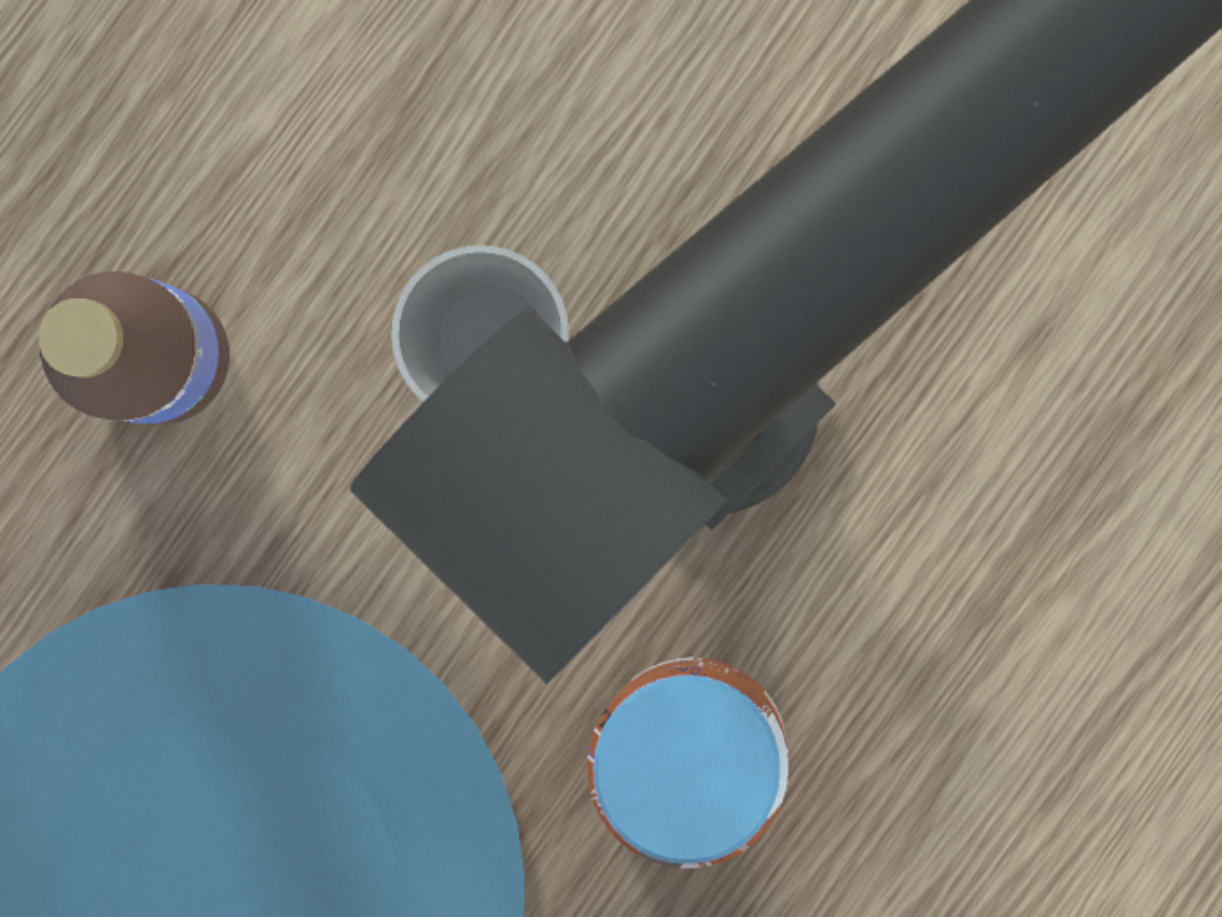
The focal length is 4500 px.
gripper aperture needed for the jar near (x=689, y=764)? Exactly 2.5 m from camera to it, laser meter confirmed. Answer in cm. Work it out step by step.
Depth = 250.0 cm, as given
Opposite edges: (588, 762), (787, 762)
Span in the image = 787 − 588 = 199 px
Physical span = depth × span in the image / focal length = 250.0 × 199 / 4500 = 11.1 cm
